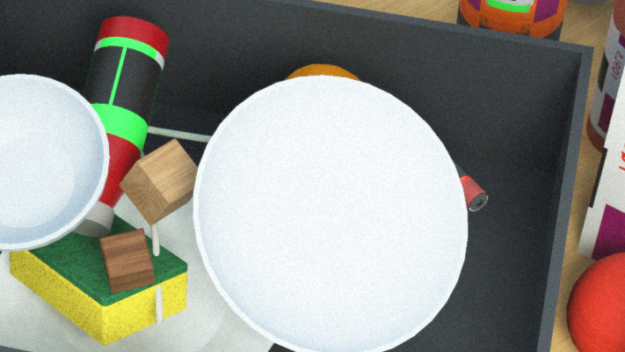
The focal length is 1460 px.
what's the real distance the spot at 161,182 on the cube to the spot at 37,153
83 mm
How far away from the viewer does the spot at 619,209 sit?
911 mm
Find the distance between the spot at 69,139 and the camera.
881 mm
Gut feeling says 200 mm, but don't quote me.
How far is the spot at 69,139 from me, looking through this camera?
881 mm
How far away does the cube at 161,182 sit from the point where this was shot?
860 mm
